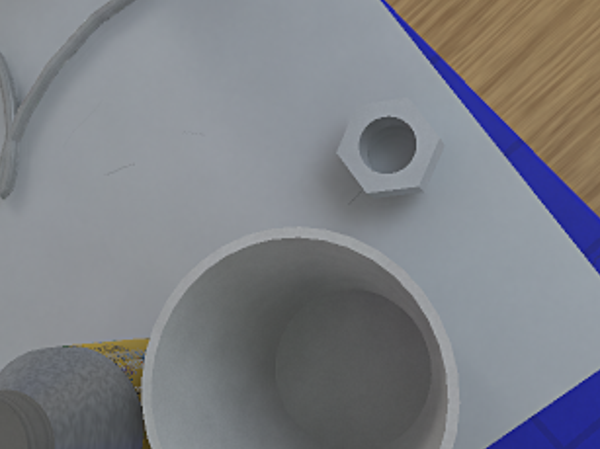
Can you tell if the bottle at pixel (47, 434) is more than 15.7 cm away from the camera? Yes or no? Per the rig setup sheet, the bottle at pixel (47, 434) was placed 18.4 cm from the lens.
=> yes
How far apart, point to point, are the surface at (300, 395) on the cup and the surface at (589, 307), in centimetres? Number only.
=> 8.3
